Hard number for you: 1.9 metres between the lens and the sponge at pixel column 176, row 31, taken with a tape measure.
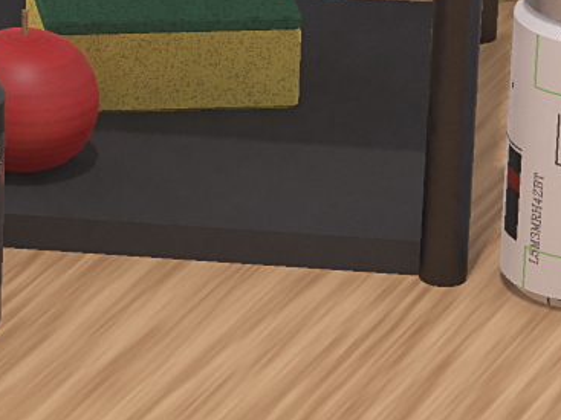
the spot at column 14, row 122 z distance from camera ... 1.83 metres
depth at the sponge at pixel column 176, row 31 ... 1.9 metres
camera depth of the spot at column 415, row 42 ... 1.98 metres
